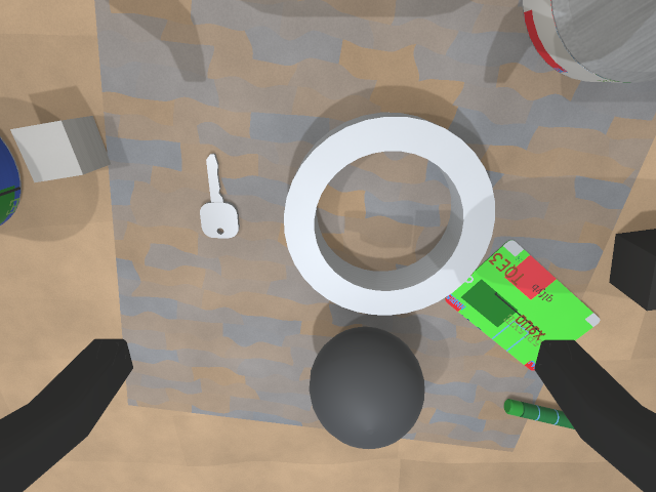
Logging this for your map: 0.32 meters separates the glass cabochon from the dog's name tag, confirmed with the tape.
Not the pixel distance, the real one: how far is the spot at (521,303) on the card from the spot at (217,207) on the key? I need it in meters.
0.19
